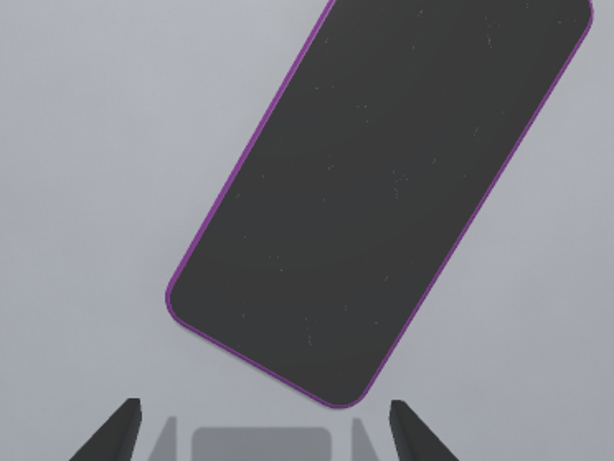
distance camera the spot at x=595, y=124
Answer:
It's 0.177m away.
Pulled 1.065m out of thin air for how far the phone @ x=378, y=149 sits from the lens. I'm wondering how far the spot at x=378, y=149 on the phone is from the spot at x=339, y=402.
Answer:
Around 0.086m.
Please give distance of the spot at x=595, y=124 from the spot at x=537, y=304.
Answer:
0.065m or so.
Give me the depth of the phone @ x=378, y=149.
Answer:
It's 0.163m away.
